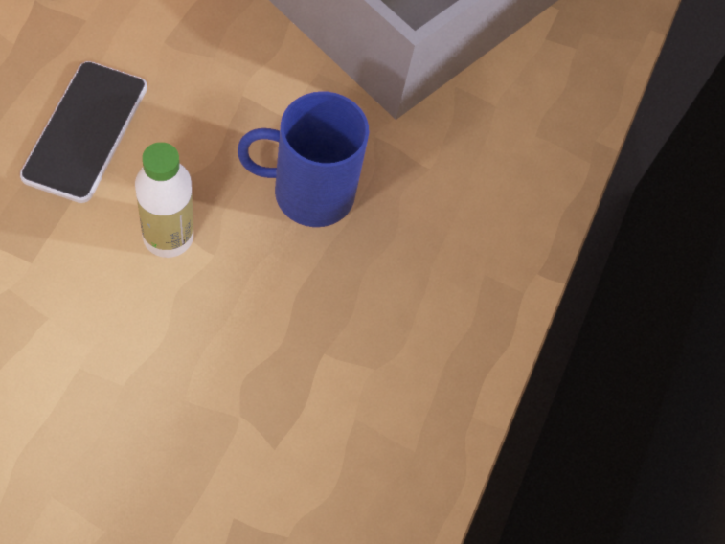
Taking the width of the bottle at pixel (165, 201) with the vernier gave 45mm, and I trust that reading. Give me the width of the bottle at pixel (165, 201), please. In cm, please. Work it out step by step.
Physical span ≈ 4.5 cm (your figure)
No estimate is needed, so the answer is 4.5 cm.
